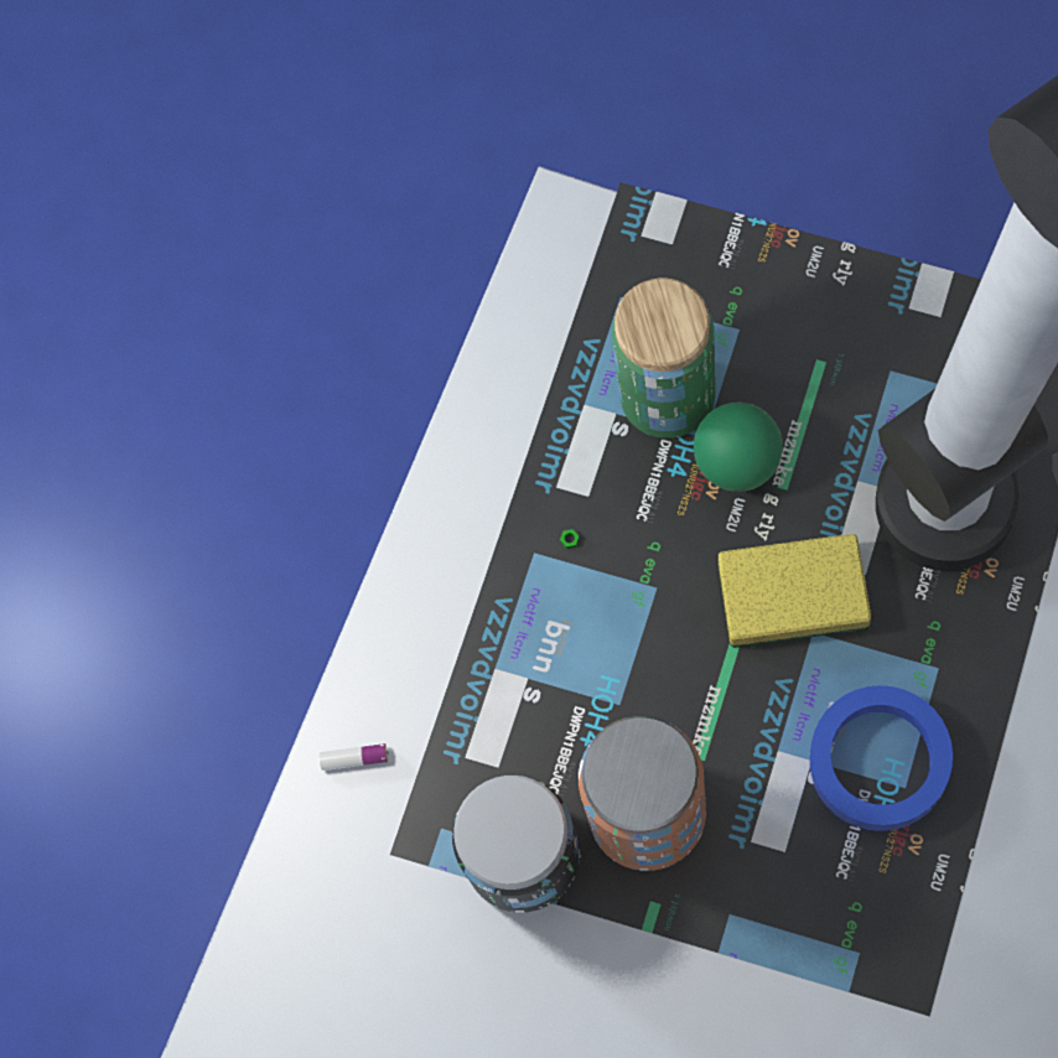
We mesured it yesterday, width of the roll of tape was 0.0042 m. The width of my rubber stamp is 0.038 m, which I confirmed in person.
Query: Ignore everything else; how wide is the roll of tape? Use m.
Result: 0.0042 m can't be right. It looks like about 0.1 m.
